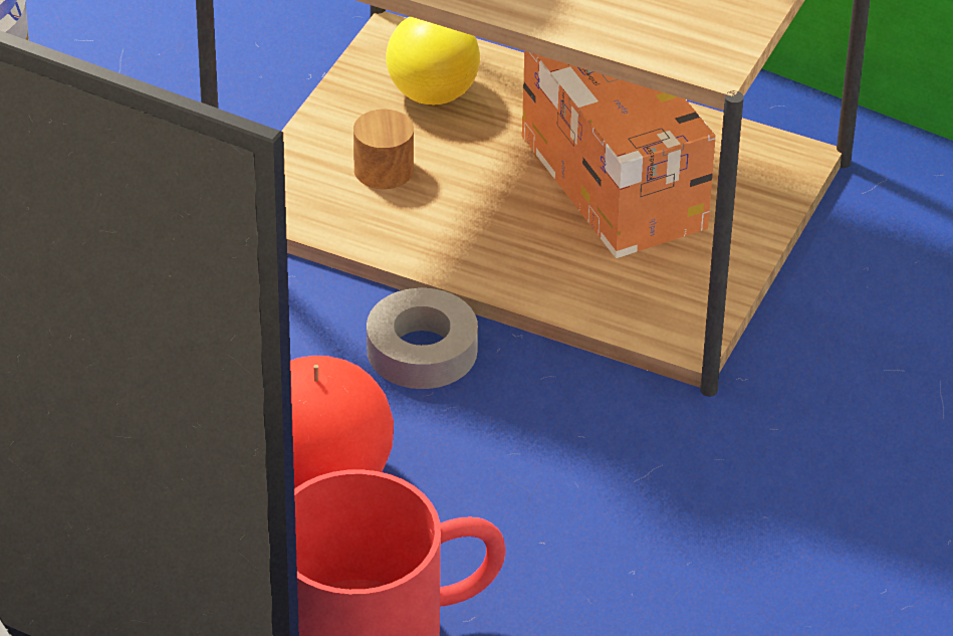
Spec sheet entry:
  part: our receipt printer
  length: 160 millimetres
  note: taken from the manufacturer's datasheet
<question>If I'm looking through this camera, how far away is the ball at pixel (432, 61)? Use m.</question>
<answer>2</answer>
